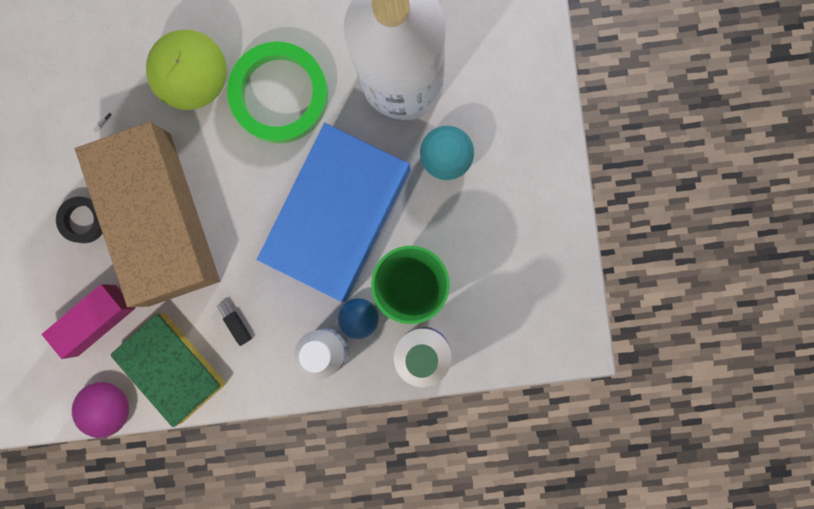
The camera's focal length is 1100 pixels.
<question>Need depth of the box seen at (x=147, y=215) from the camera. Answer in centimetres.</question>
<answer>109.9 cm</answer>
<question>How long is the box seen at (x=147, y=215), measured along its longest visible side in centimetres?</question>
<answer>17.5 cm</answer>
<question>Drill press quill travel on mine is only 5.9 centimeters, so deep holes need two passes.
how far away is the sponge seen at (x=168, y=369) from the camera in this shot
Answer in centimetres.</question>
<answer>114.1 cm</answer>
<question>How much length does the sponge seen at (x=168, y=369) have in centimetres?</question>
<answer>10.3 cm</answer>
